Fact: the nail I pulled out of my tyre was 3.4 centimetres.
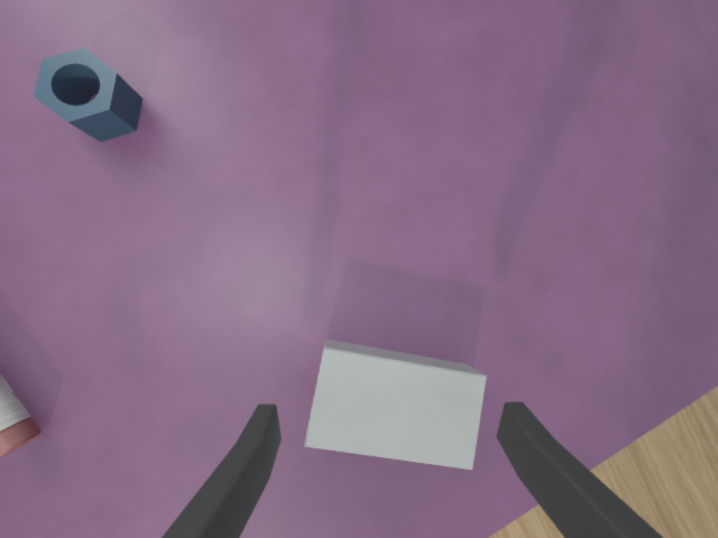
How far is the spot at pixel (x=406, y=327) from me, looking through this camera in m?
0.144 metres
